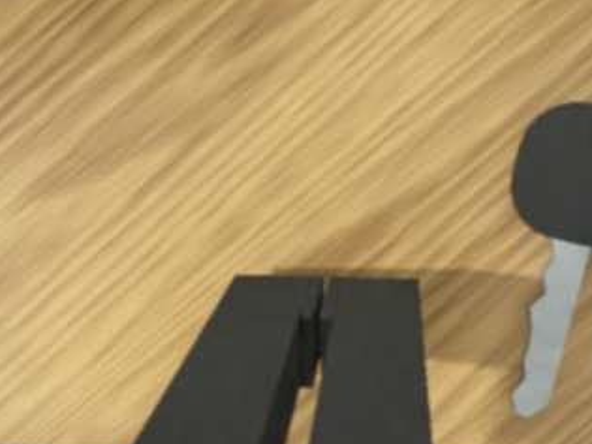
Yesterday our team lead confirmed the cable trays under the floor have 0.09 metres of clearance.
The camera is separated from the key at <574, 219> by 0.12 metres.
